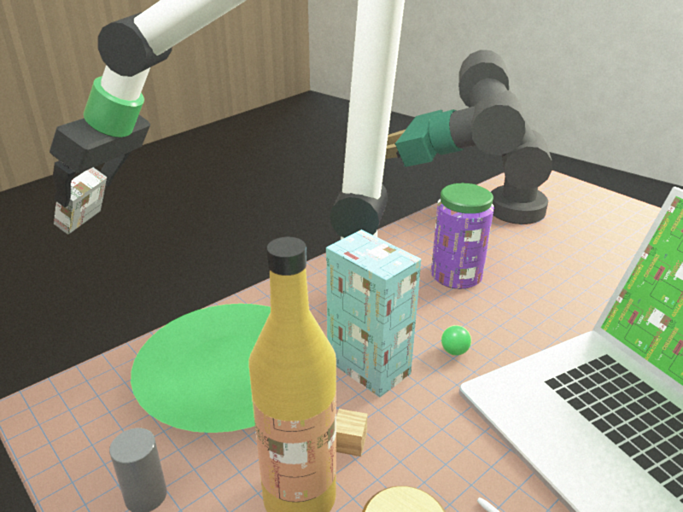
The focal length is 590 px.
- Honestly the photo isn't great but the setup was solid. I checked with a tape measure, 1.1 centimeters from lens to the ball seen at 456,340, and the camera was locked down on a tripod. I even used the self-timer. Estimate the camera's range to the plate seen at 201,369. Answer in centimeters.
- 76.9 centimeters.
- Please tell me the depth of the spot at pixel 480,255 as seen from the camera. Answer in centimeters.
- 90 centimeters.
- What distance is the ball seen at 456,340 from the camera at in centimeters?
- About 77.5 centimeters, going by the photo. Is 1.1 centimeters a typo?
